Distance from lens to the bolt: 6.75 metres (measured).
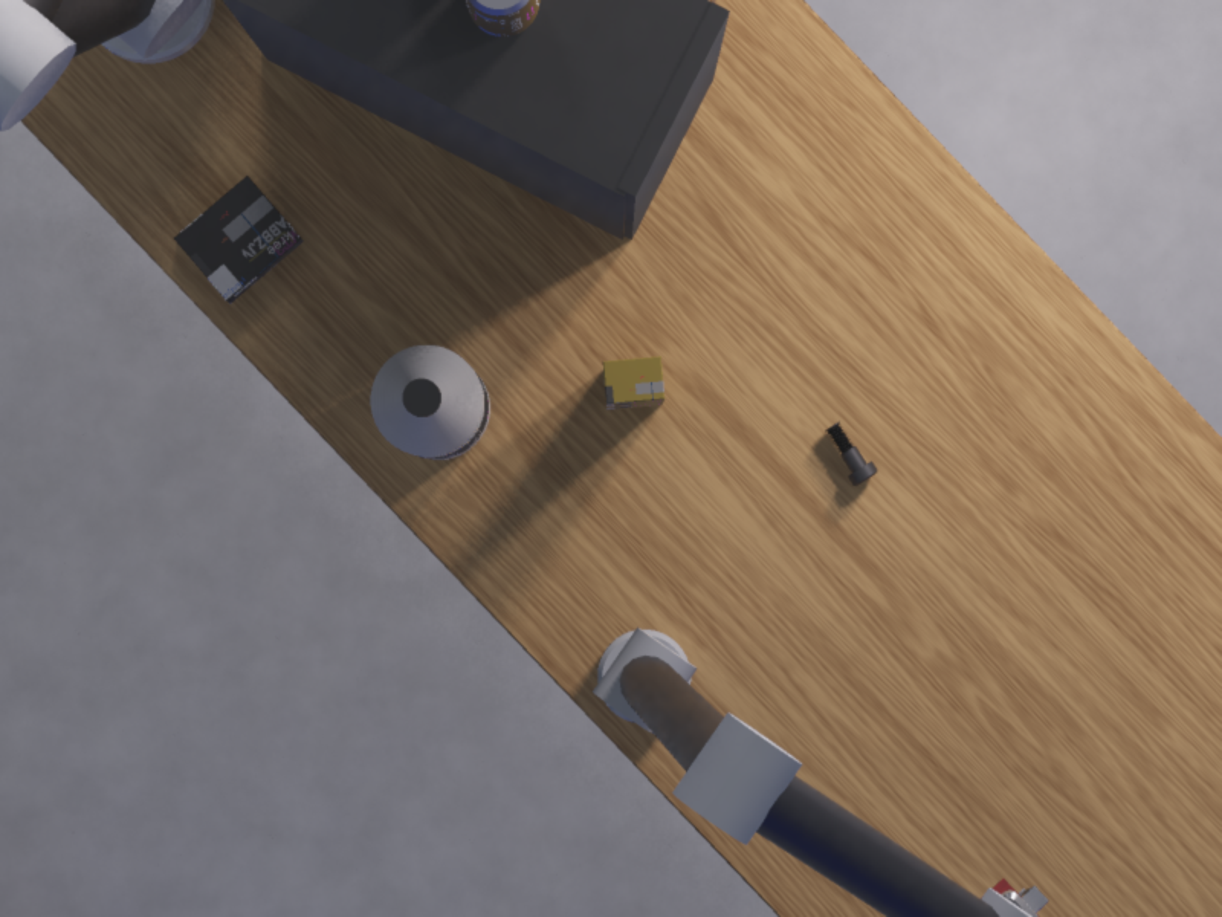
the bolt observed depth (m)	6.75
